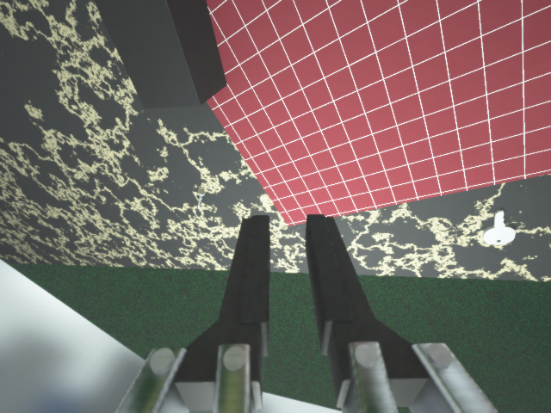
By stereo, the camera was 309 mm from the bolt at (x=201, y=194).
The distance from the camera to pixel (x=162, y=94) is 188 mm.
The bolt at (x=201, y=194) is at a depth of 309 mm.
